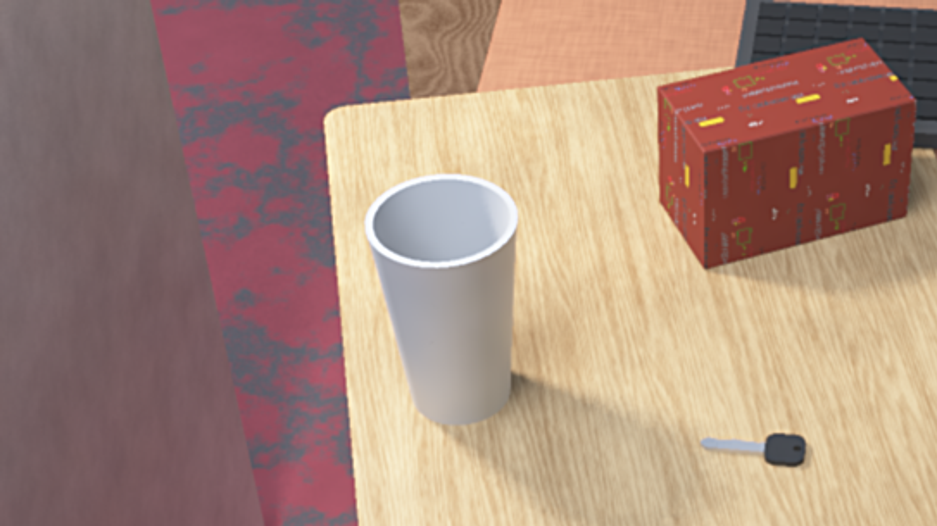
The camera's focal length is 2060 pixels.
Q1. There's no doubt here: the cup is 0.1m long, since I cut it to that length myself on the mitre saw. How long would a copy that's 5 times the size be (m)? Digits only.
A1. 0.5

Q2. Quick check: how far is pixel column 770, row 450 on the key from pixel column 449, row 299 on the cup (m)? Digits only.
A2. 0.142

